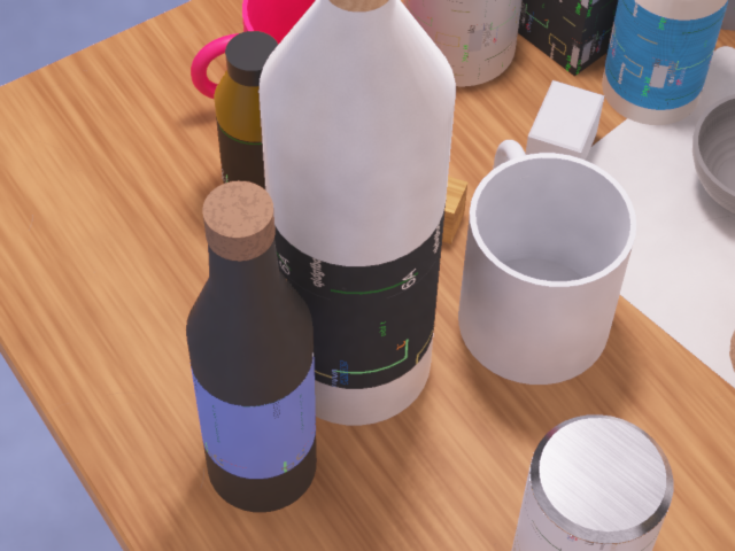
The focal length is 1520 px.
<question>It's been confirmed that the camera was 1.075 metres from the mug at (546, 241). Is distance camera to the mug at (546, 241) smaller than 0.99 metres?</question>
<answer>no</answer>
